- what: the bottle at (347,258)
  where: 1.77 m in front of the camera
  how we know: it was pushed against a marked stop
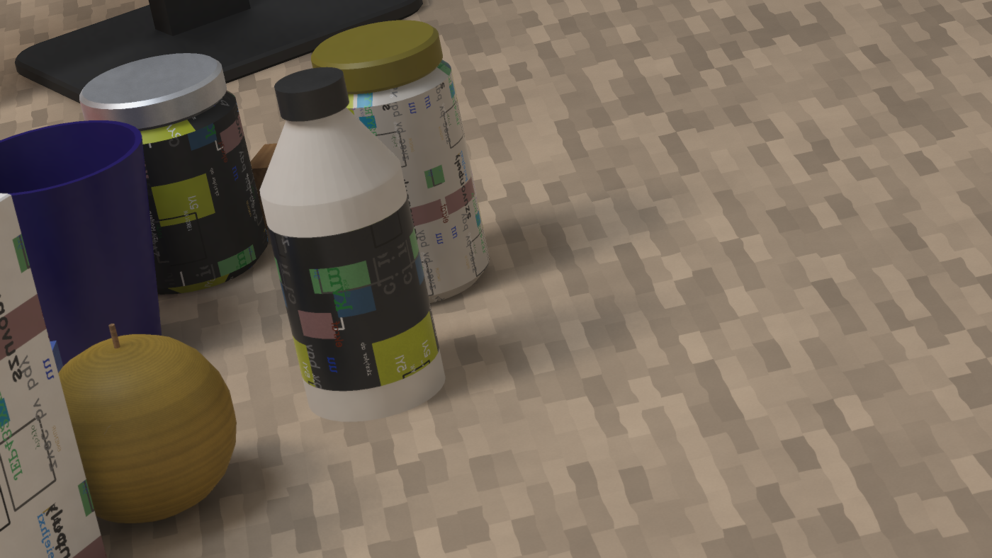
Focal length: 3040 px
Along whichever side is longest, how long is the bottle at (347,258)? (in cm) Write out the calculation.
Distance = 177.0 cm (as stated)
Opposite edges: (306, 69), (382, 417)
Apparent span = √((382 − 306)² + (417 − 69)²) = 356 px
True span = distance × apparent span ÷ focal length = 177.0 × 356 ÷ 3040 = 20.7 cm
